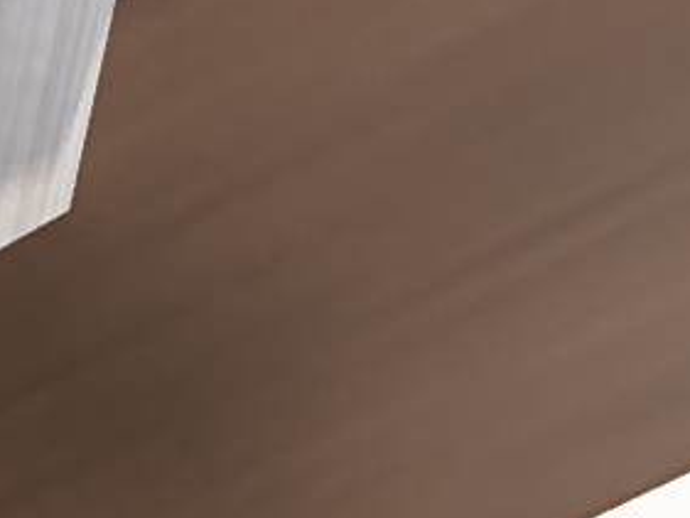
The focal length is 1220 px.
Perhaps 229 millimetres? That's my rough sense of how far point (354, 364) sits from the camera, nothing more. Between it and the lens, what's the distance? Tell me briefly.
Around 126 millimetres.
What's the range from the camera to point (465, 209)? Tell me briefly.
123 millimetres from the camera.
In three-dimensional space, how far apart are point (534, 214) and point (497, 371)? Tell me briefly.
Roughly 17 millimetres in a straight line.
